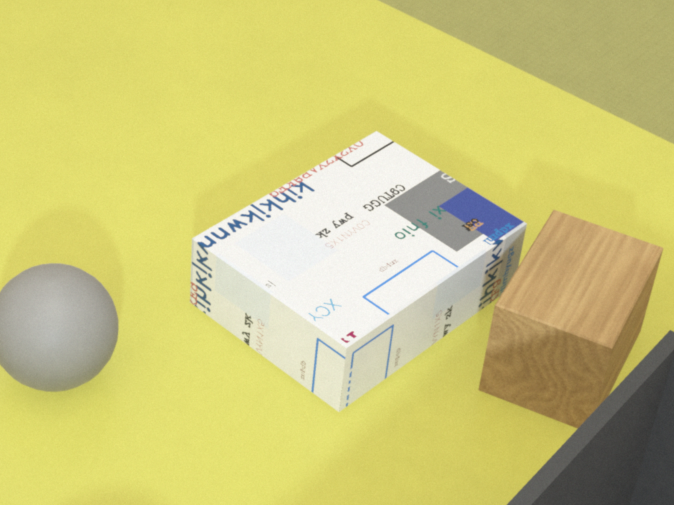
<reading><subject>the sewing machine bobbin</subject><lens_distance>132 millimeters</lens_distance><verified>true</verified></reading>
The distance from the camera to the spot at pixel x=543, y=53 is 1988 millimeters.
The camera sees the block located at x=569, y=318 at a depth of 507 millimeters.
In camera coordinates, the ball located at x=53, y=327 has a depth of 492 millimeters.
